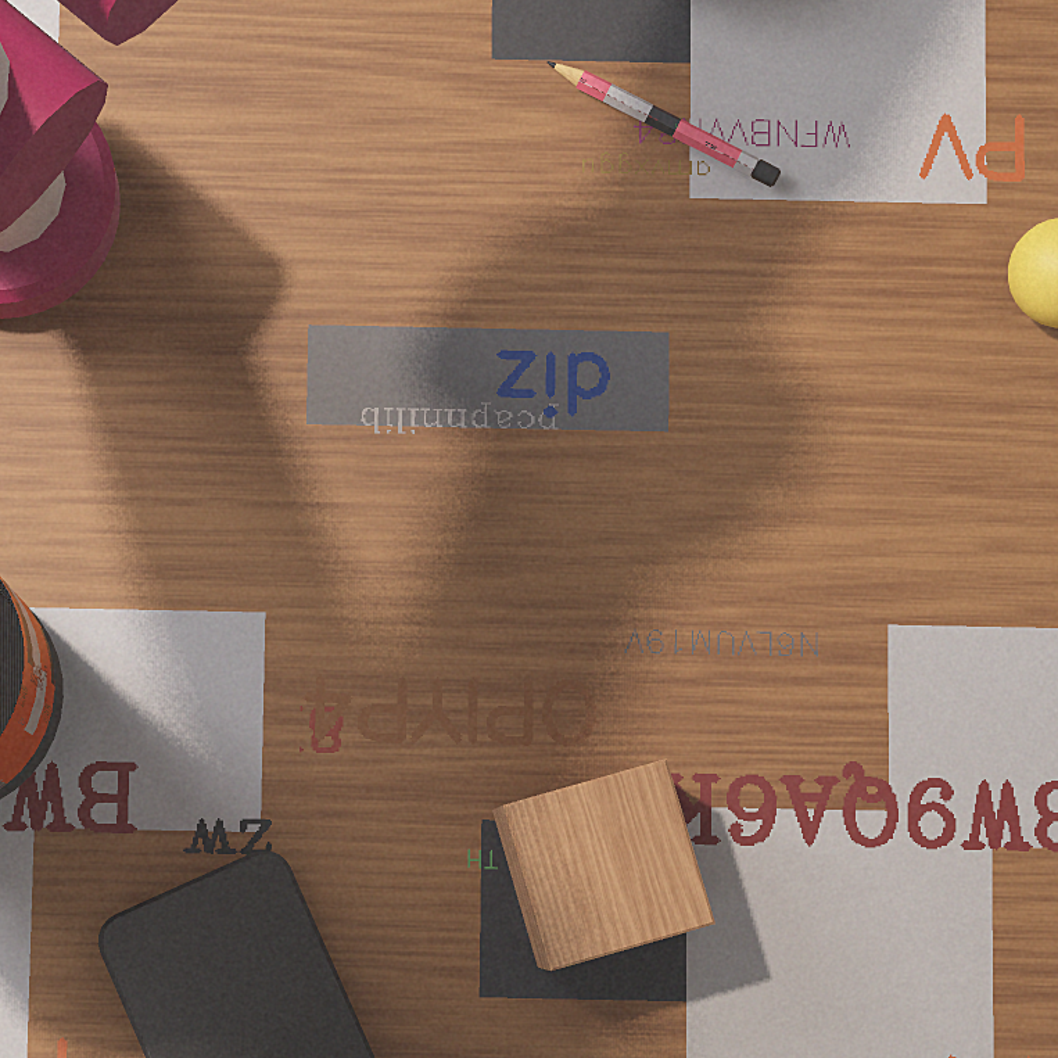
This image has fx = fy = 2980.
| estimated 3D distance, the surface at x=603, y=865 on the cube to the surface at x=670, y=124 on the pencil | 27.8 centimeters |
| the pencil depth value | 109.2 centimeters |
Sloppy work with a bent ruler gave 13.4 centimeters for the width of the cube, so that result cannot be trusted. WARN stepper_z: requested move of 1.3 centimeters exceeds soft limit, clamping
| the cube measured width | 6.2 centimeters |
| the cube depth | 100.9 centimeters |
